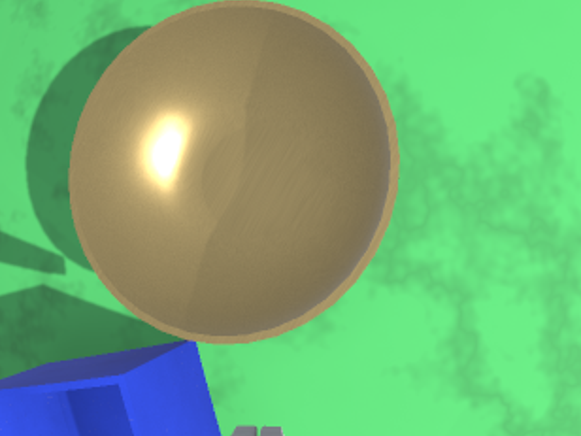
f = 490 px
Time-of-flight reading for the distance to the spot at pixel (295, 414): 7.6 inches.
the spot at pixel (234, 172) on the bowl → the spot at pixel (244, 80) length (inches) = 1.5
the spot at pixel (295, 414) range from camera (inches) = 7.6
